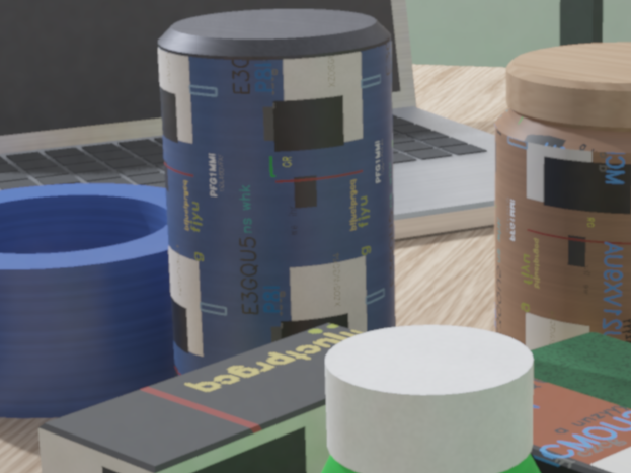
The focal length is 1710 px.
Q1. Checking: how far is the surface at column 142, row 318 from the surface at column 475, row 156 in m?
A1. 0.314 metres

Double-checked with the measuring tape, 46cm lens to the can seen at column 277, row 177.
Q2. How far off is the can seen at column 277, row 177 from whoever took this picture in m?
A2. Based on your figure, 0.46 metres.

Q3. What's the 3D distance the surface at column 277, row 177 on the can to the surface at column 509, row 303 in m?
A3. It comes to 0.119 metres.

